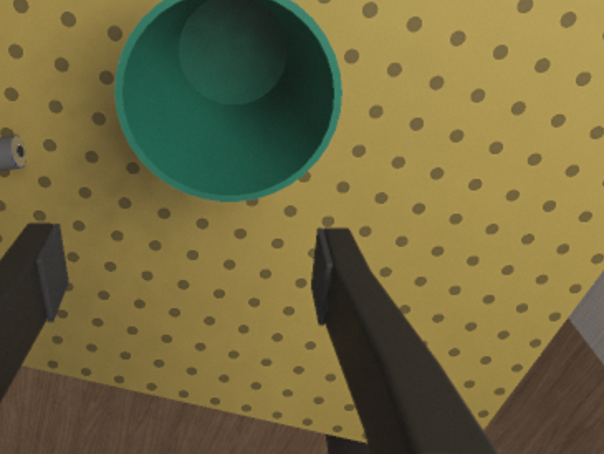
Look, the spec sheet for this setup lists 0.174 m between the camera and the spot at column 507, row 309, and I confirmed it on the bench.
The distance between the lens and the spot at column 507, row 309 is 0.174 m.
